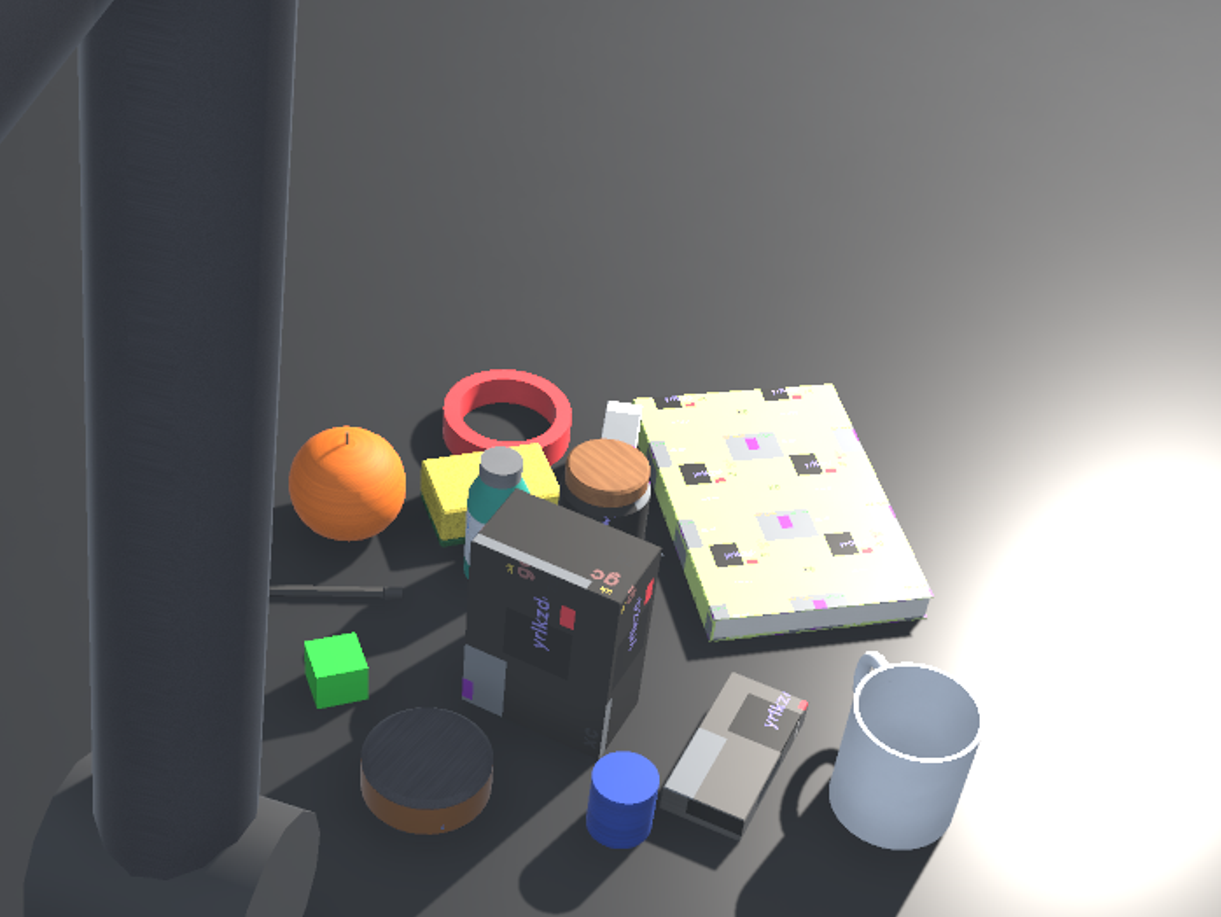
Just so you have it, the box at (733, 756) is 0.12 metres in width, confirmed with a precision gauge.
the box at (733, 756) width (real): 0.12 metres
